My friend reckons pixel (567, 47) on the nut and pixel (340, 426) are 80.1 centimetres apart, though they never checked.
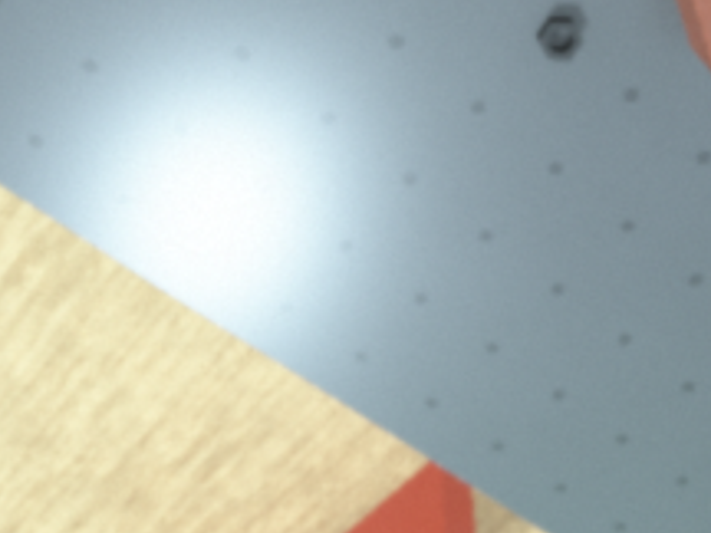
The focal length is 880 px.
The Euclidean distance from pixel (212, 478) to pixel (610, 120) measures 152.5 centimetres.
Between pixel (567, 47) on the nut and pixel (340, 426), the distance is 139.1 centimetres.
